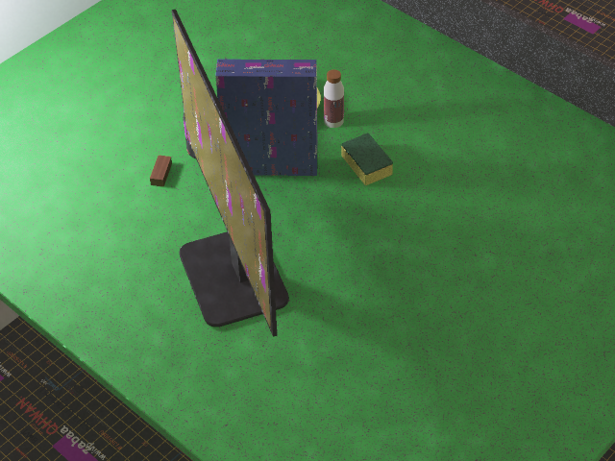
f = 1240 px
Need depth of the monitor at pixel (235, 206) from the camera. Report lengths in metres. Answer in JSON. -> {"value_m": 2.17}
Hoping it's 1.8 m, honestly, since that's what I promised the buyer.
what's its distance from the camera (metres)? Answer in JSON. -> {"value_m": 2.17}
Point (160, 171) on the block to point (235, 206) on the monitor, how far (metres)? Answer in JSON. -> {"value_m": 0.48}
